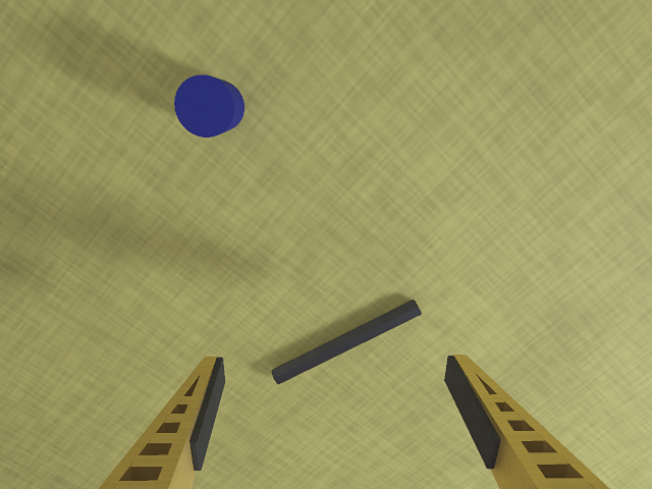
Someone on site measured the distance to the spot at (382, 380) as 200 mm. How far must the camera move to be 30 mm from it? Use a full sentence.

That comes to 170 mm.

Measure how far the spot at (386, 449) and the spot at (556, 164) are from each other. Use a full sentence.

Measured in 3D, the distance from the spot at (386, 449) to the spot at (556, 164) is 162 mm.

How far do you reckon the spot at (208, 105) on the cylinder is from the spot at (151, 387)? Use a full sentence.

The Euclidean distance from the spot at (208, 105) on the cylinder to the spot at (151, 387) measures 141 mm.

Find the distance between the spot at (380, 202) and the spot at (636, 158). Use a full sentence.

The spot at (380, 202) and the spot at (636, 158) are 106 mm apart.

